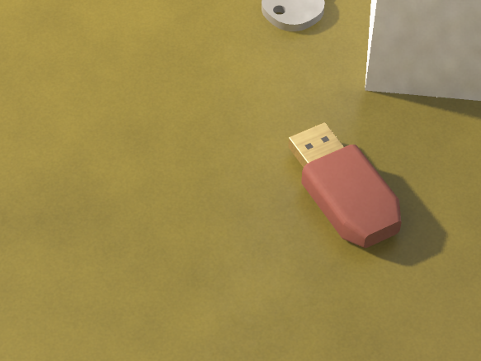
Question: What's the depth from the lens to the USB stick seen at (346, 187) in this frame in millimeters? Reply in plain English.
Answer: I'd estimate 346 mm.

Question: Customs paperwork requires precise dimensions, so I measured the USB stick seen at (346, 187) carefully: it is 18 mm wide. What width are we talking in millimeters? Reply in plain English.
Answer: The answer is 18 mm.

